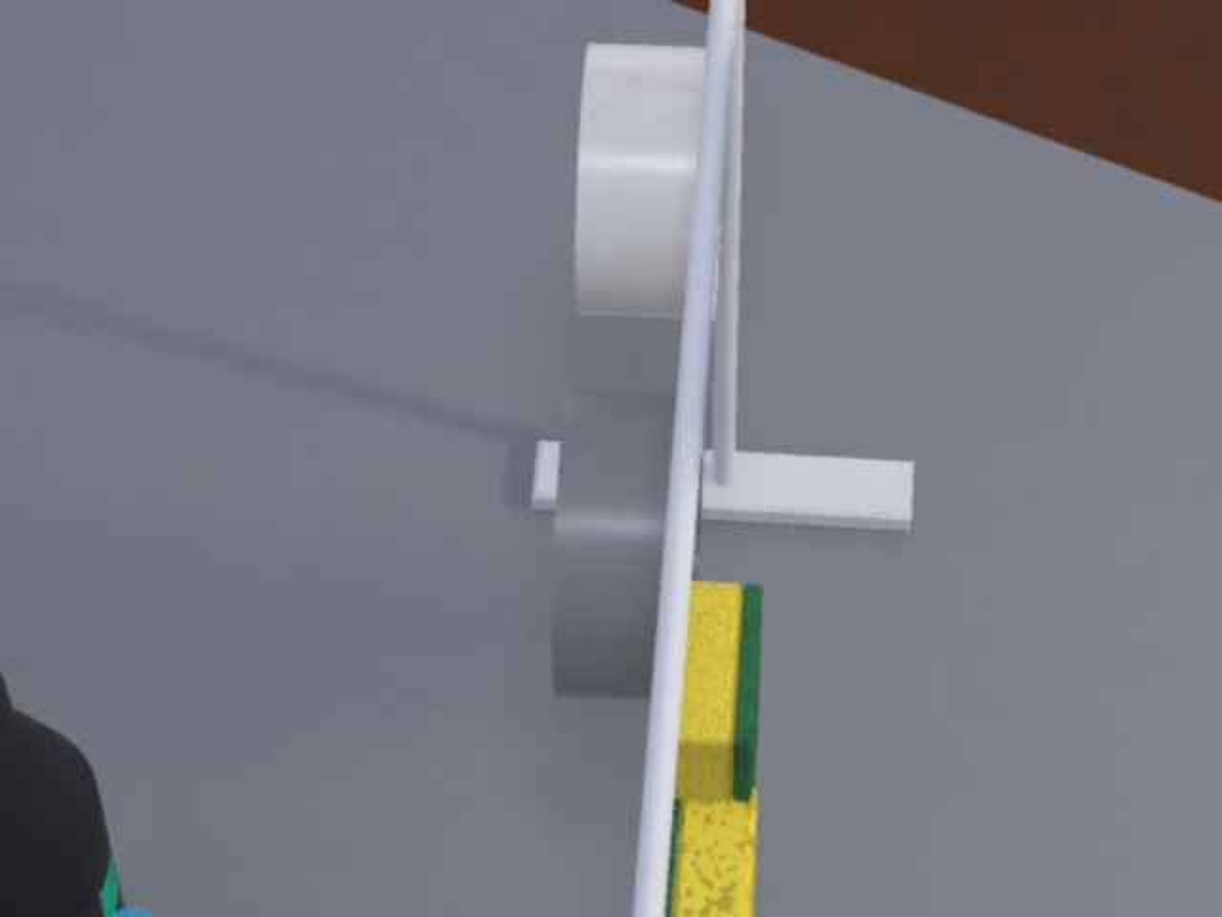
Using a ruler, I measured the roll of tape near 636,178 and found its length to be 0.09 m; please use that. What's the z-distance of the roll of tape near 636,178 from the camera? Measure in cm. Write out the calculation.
Real size ≈ 9.0 cm (as stated)
Edges: (624, 313), (646, 47)
Size in the image = √((646 - 624)² + (313 - 47)²) = 267 px
Focal length ≈ 4200 px
Distance from the camera = focal length × real size / size in the image = 4200 × 9.0 / 267 = 141.6 cm
